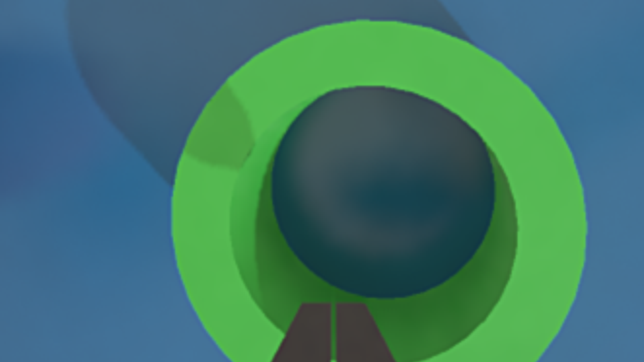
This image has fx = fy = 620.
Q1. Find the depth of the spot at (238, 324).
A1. 17.7 centimeters

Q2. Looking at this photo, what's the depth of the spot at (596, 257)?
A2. 20.5 centimeters

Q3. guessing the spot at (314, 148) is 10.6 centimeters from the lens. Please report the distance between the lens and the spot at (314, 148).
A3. 21.3 centimeters

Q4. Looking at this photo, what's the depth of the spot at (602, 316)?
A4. 20.9 centimeters

